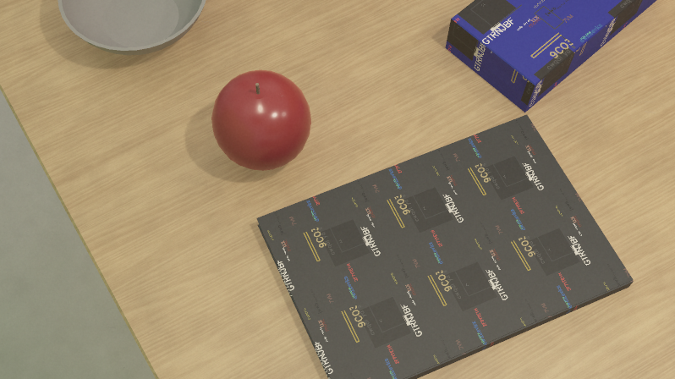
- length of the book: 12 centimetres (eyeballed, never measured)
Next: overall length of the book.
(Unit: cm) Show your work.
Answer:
Depth ≈ 62.9 cm
Opposite edges: (299, 314), (577, 194)
Apparent span = √((577 - 299)² + (314 - 194)²) = 303 px
Focal length ≈ 840 px
Actual span = depth × apparent span / focal length = 62.9 × 303 / 840 = 22.7 cm
